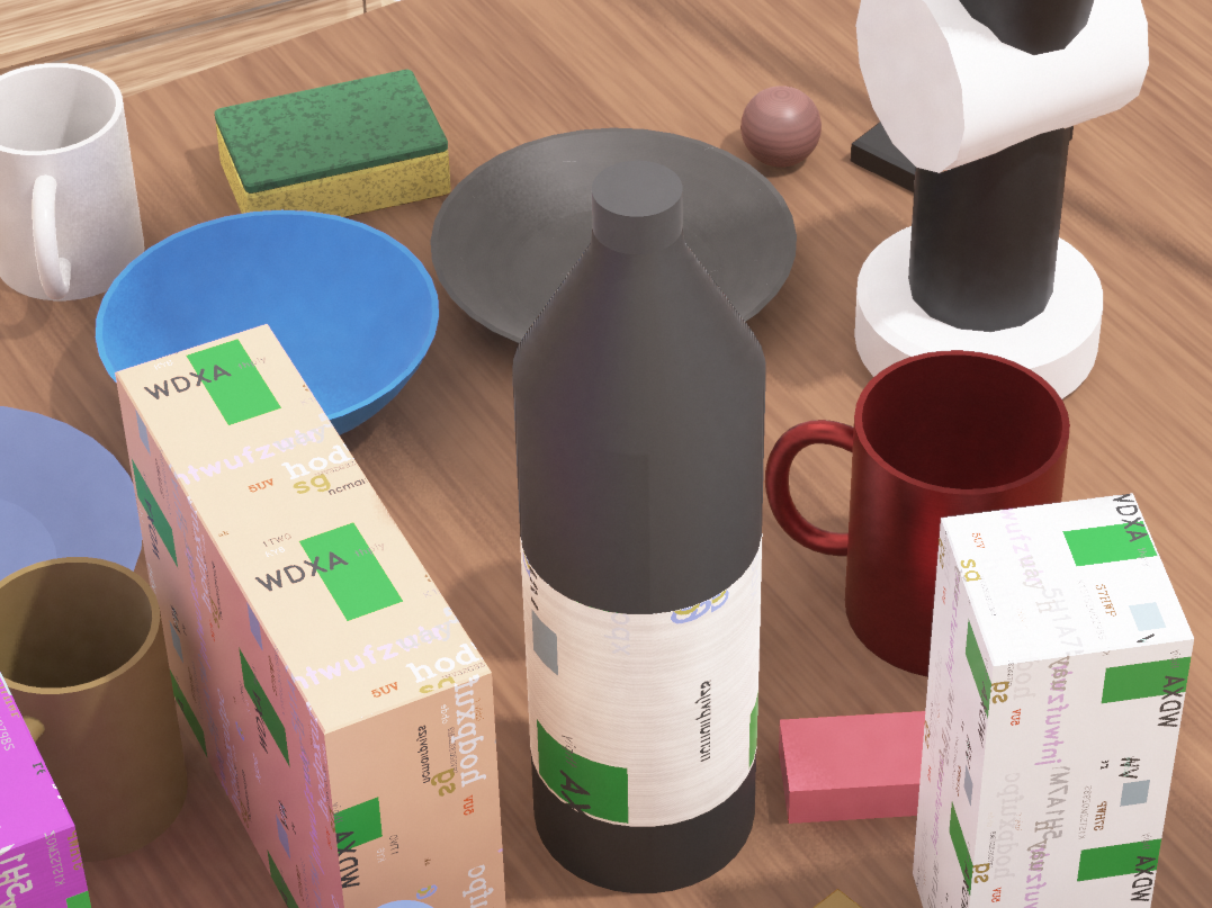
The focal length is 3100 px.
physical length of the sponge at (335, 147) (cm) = 10.6
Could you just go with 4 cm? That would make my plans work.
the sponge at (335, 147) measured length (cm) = 10.6
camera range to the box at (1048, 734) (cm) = 105.4
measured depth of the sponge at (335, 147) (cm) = 149.5
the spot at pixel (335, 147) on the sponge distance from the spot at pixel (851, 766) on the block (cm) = 44.9
